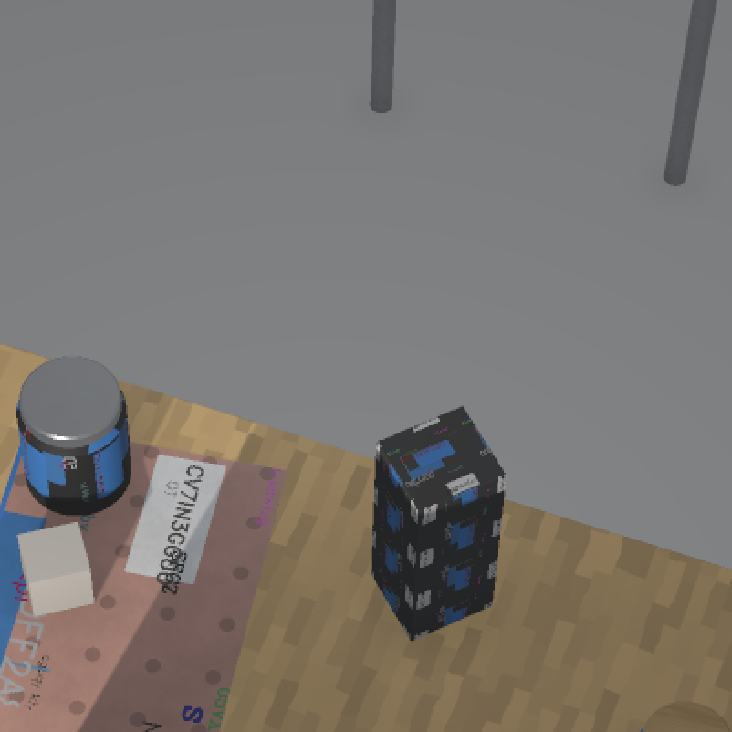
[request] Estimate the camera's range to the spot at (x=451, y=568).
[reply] 2.35 metres
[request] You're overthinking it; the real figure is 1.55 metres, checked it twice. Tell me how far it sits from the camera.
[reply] 1.55 metres
